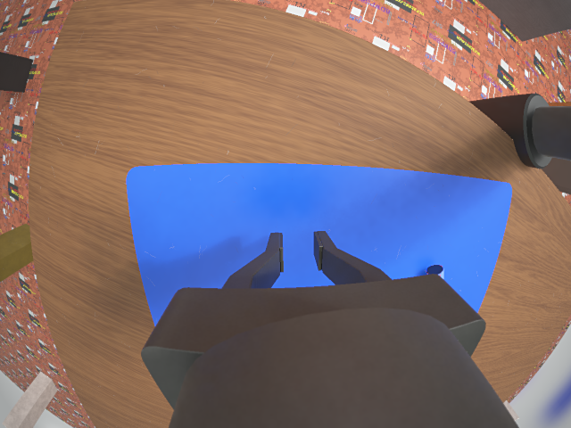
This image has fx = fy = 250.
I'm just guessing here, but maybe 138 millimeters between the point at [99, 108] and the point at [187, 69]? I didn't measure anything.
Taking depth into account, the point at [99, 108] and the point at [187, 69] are 92 millimeters apart.
